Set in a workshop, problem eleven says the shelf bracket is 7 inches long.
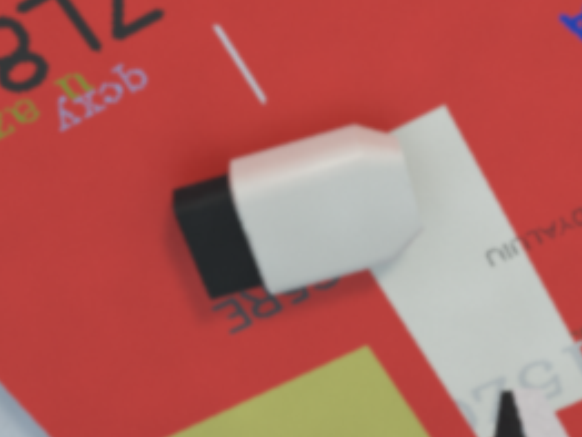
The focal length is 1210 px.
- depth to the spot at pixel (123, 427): 9 inches.
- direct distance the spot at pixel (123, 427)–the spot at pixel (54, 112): 3 inches.
